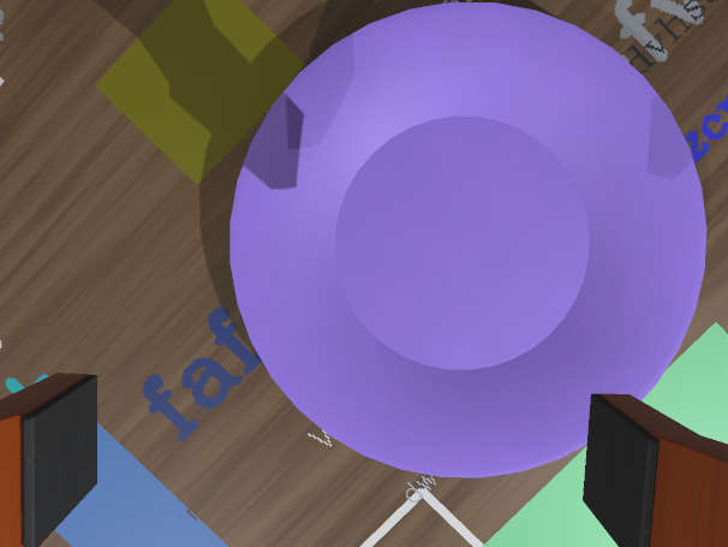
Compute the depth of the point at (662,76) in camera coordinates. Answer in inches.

9.2 inches

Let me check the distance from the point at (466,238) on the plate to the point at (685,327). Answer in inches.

3.2 inches

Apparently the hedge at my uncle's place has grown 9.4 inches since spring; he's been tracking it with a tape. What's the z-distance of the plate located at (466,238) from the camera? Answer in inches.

9.3 inches

